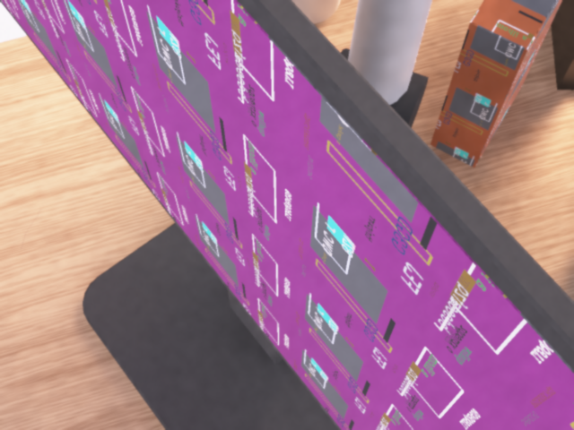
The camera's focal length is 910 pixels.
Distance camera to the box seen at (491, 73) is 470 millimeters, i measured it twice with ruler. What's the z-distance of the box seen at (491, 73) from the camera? 470 millimeters
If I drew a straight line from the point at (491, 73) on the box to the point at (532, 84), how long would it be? 125 millimeters
